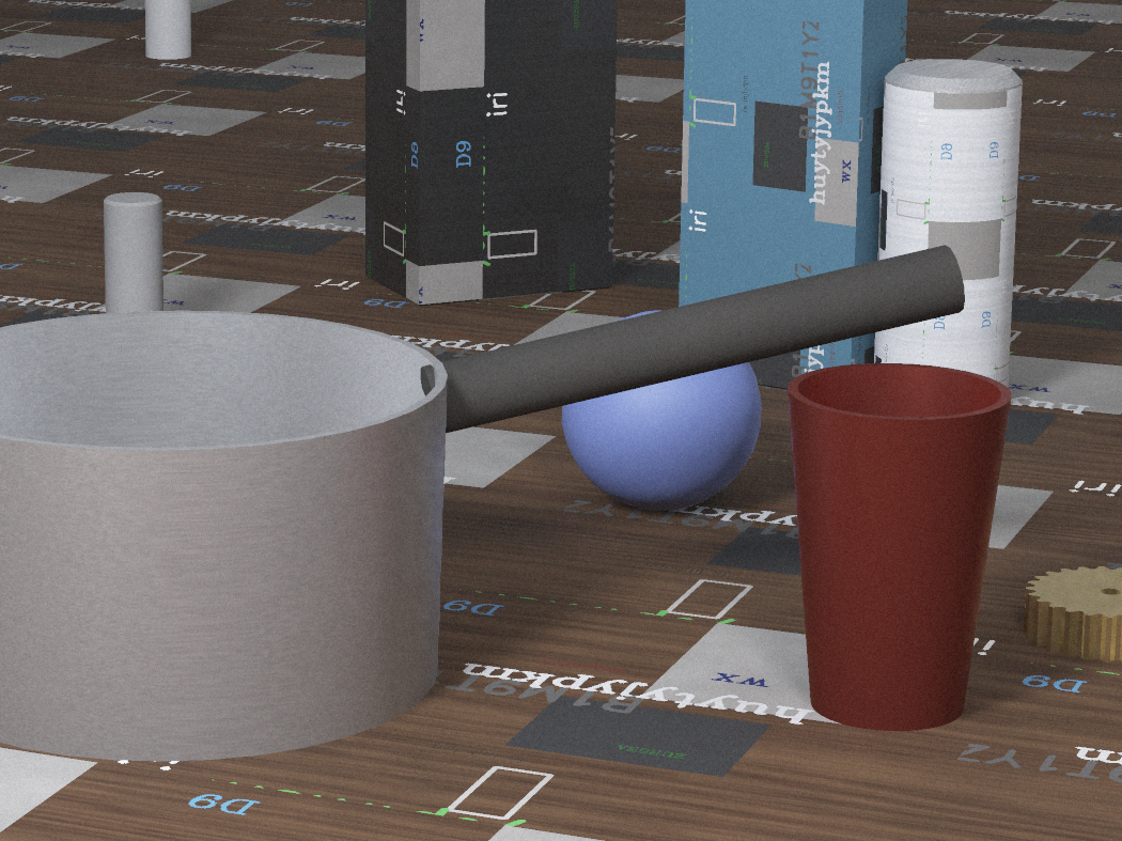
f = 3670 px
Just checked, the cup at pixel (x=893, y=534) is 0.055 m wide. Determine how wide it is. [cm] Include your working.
True span ~ 5.5 cm (given)
So the width is 5.5 cm.
